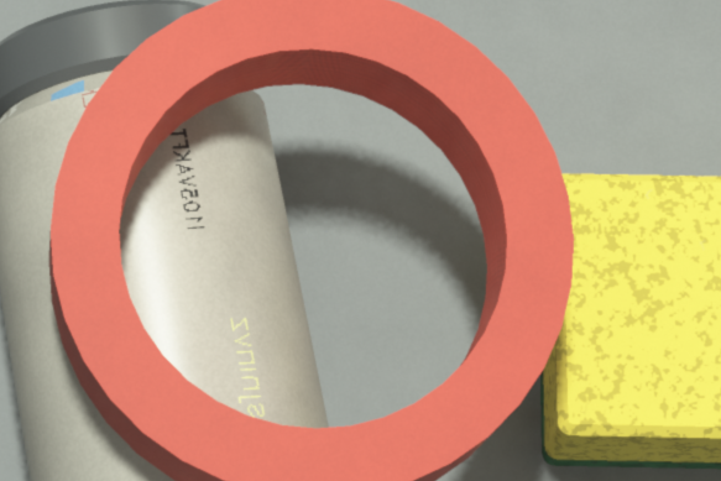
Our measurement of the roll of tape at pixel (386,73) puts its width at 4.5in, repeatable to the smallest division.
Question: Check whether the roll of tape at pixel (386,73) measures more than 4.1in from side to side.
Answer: Yes

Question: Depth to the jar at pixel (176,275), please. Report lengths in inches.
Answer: That's 25.2in.

